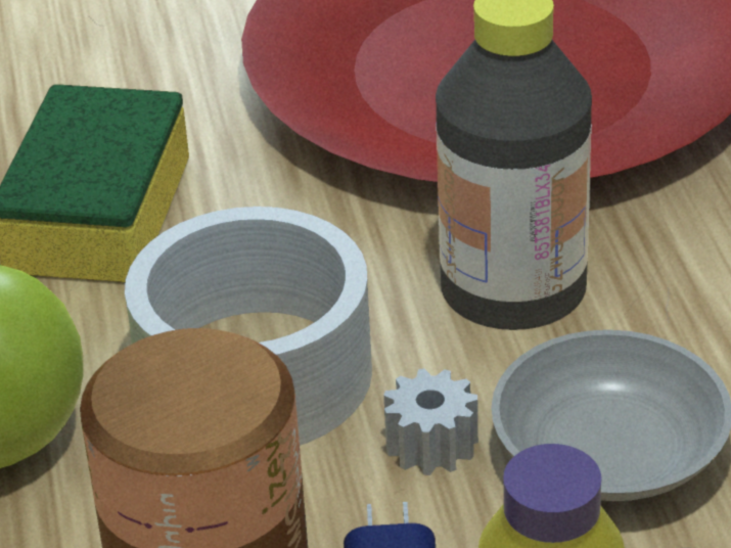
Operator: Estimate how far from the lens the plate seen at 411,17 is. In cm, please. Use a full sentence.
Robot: The camera sees the plate seen at 411,17 at a depth of 104.7 centimeters.
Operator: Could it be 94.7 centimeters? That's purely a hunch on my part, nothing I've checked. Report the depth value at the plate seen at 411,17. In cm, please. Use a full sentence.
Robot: The plate seen at 411,17 is at a depth of 104.7 centimeters.
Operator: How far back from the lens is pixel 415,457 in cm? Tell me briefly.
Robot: The depth at pixel 415,457 is 80.5 centimeters.
